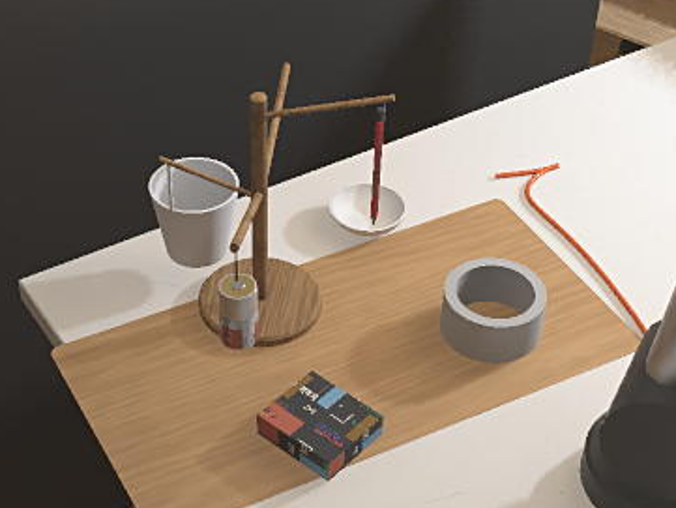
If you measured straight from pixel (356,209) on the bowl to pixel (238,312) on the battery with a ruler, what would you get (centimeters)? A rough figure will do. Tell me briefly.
~35 centimetres

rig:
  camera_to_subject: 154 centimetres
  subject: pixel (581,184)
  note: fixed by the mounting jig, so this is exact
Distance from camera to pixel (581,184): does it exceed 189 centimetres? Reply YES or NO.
NO

